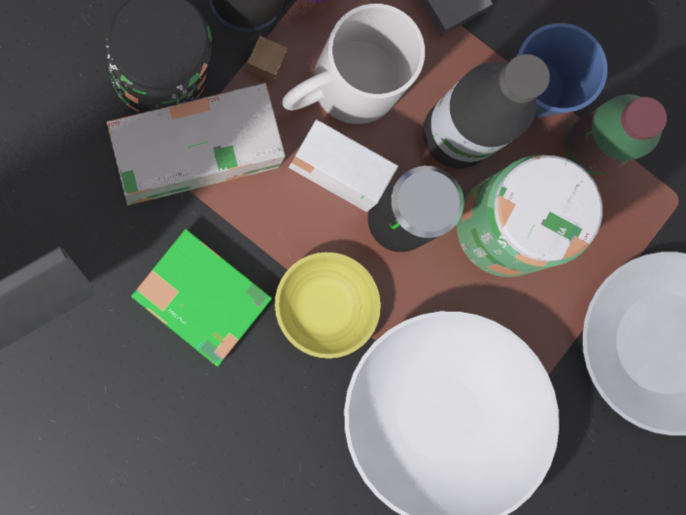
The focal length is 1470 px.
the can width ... 5 cm
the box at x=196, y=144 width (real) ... 7 cm
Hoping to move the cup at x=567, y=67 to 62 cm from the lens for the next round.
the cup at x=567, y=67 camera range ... 120 cm
